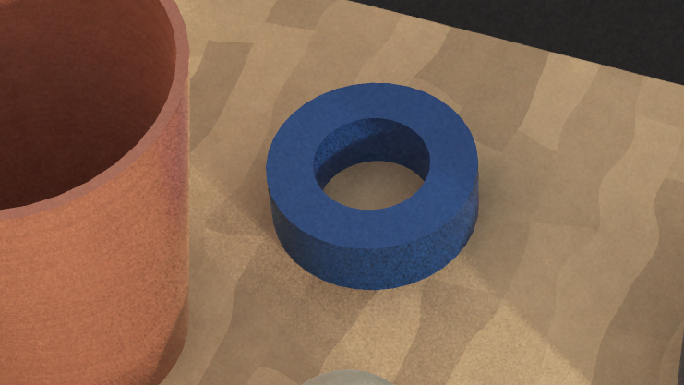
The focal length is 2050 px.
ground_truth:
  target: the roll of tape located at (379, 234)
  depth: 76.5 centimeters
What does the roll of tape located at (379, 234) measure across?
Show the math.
Distance ≈ 76.5 cm (given)
Edge pixels: (268, 189), (477, 183)
Size in the image = √((477 − 268)² + (189 − 183)²) = 209 px
Actual size = distance × size in the image / focal length = 76.5 × 209 / 2050 = 7.8 cm
